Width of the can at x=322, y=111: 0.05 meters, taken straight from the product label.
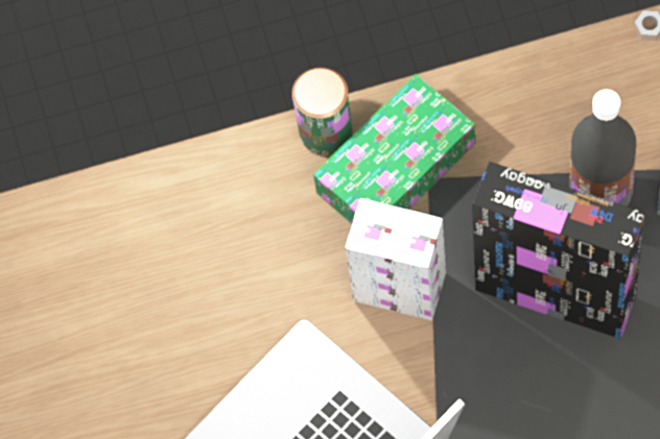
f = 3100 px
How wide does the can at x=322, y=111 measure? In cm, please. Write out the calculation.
Real size = 5.0 cm, as given
Answer: 5.0 cm
